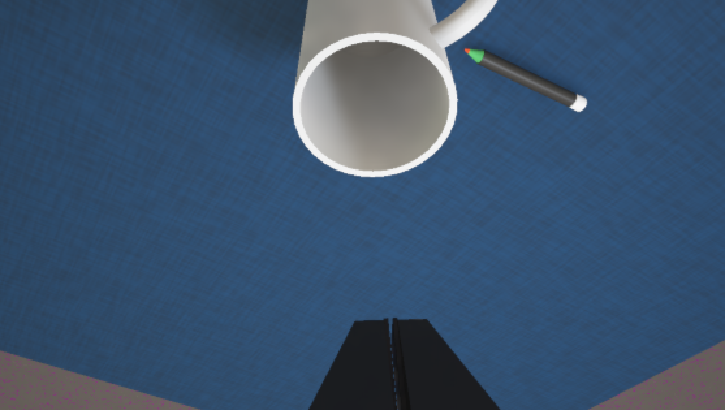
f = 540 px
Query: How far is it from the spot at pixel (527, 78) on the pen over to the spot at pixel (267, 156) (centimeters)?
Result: 17.6 cm
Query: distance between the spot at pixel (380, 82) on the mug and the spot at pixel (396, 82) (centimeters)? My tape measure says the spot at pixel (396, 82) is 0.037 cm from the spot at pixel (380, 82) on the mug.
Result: I think there's been a mix-up: it looks like 1 cm, not 0.037 cm.
